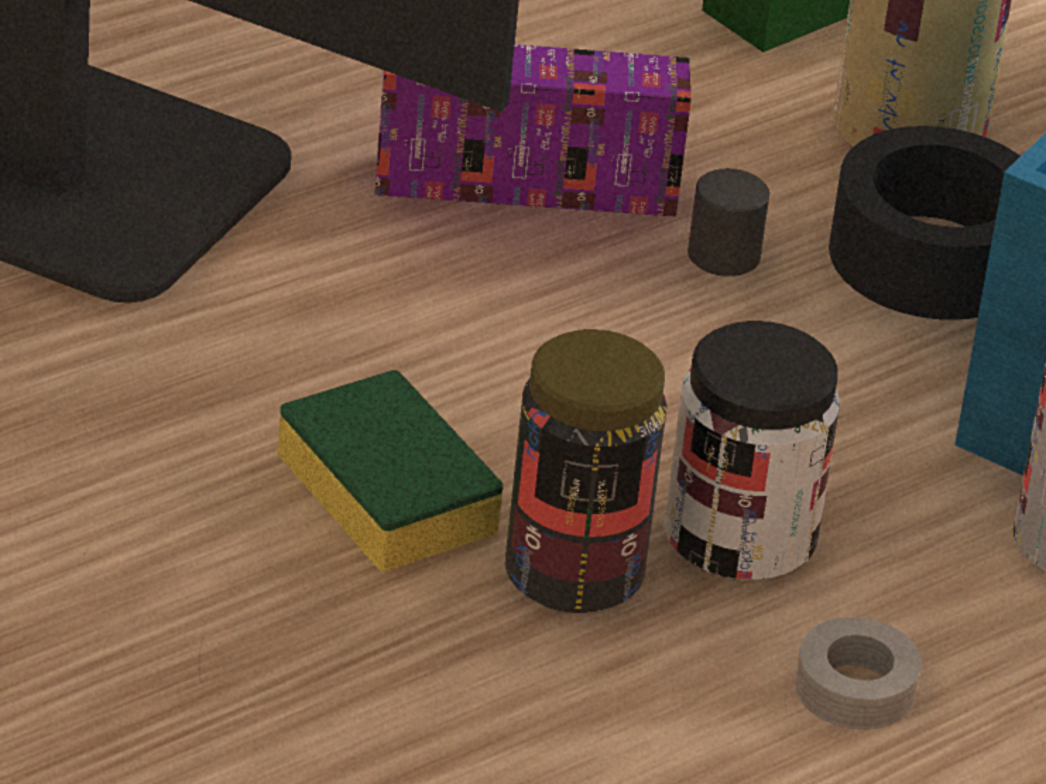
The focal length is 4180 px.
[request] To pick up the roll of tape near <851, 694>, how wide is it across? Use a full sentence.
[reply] For the roll of tape near <851, 694>, the width is 0.2 ft.
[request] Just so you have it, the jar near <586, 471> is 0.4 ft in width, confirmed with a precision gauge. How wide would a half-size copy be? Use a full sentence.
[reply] That comes to 0.2 ft.
